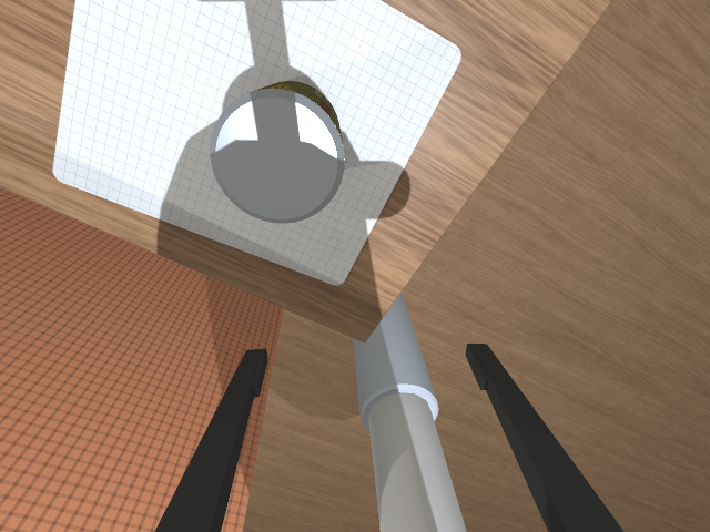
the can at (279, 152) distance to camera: 21 centimeters.
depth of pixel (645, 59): 104 centimeters.
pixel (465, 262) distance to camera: 129.6 centimeters.
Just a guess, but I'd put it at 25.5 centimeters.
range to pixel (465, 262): 129.6 centimeters.
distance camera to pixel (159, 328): 75.2 centimeters.
